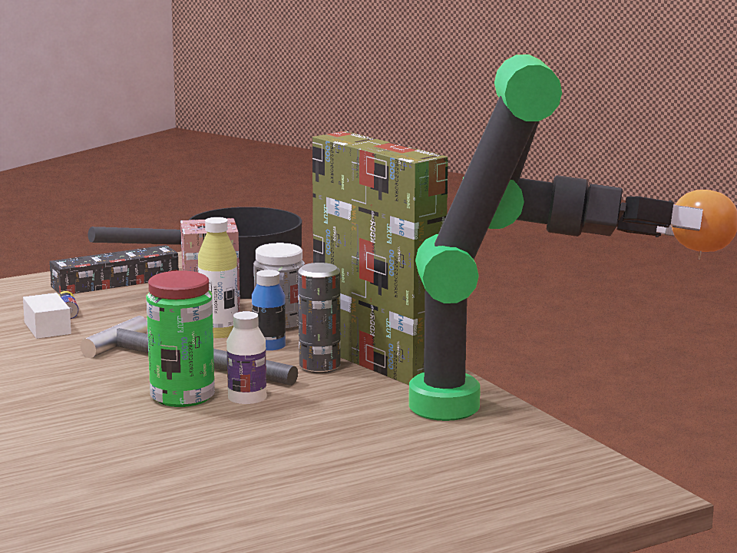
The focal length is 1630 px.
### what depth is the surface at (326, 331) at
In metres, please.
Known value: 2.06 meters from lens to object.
2.06 m

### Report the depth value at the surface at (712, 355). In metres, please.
4 m

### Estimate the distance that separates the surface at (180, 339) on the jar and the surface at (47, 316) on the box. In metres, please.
0.34 m

